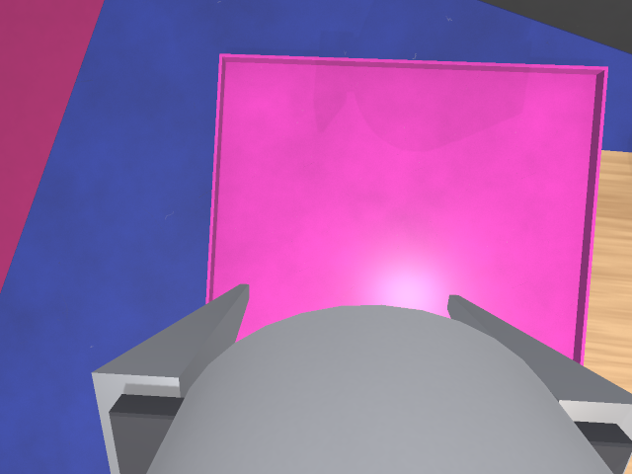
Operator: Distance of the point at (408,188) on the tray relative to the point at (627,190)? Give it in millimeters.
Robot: 149
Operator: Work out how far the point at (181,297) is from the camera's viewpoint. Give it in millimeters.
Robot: 281
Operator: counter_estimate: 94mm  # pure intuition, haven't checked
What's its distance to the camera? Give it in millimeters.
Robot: 281
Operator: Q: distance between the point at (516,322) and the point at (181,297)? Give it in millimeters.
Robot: 242
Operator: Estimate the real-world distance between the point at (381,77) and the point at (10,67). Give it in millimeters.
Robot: 1334
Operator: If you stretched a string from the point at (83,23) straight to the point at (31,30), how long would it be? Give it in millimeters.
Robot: 162
